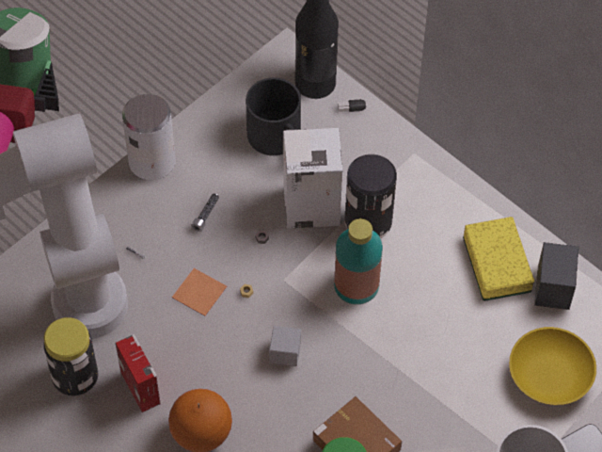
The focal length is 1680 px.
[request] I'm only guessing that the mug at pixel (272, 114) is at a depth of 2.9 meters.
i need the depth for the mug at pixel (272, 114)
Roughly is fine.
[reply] 2.4 meters.
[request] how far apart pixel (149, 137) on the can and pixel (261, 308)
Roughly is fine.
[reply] 0.3 meters.
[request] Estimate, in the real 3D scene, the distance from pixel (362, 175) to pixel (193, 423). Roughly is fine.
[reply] 0.4 meters.
